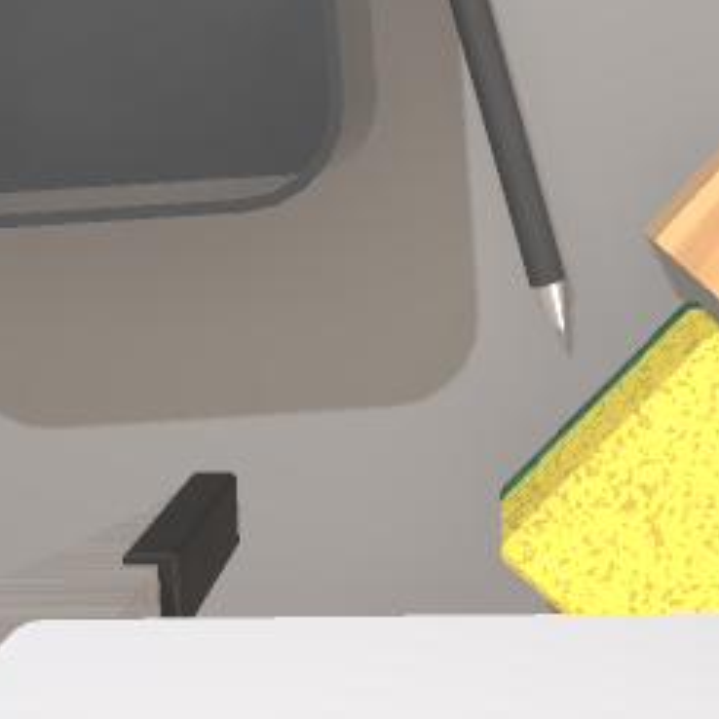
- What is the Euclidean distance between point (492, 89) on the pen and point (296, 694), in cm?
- Approximately 18.5 cm.
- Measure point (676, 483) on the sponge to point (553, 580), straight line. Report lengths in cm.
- Estimated: 3.4 cm.
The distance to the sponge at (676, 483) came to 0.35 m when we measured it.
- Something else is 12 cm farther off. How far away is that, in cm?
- That would be 47 cm.
